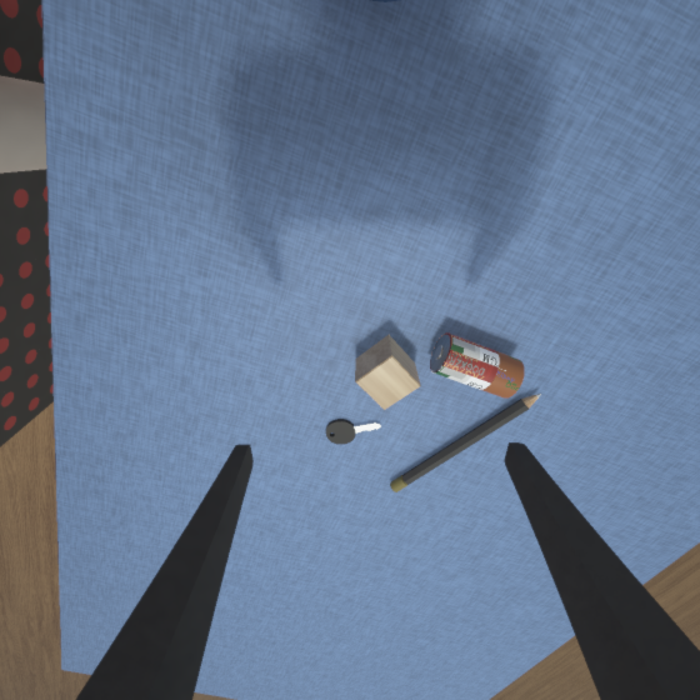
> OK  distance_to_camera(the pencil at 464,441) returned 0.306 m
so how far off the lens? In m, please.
0.306 m
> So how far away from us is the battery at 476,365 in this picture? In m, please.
0.247 m
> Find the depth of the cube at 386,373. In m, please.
0.247 m
